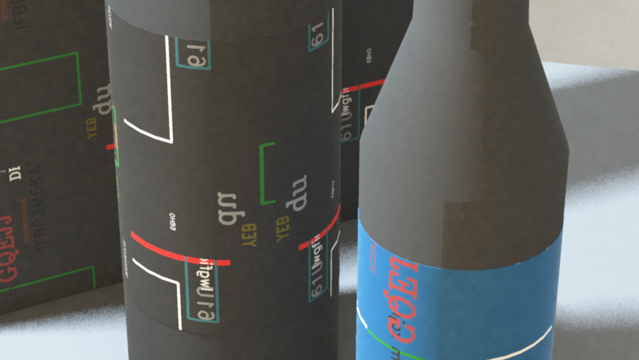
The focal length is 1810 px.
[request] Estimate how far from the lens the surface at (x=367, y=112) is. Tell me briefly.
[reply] 71.7cm, roughly.
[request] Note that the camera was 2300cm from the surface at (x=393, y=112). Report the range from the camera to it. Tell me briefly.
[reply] 2300cm can't be right. It looks like about 50.1cm.
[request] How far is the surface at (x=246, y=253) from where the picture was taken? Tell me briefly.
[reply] Depth: 59cm.
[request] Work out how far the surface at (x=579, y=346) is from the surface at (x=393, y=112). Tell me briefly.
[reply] Straight line: 20cm.
